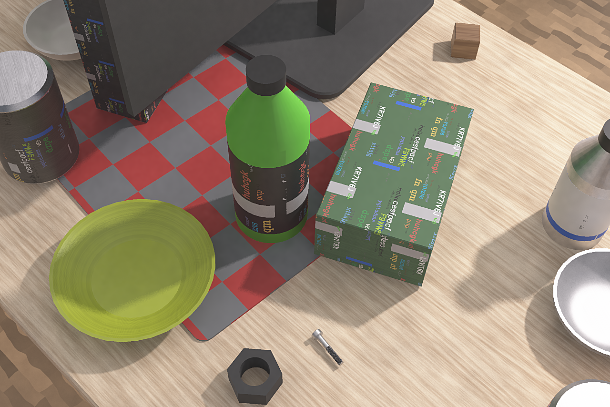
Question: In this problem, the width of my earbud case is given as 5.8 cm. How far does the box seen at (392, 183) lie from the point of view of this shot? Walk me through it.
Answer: Actual span ≈ 10.0 cm
Edges: (337, 164), (447, 198)
Span in pixels = √((447 - 337)² + (198 - 164)²) = 115 px
Focal length ≈ 770 px
Depth = focal length × actual span / span in pixels = 770 × 10.0 / 115 = 67.0 cm
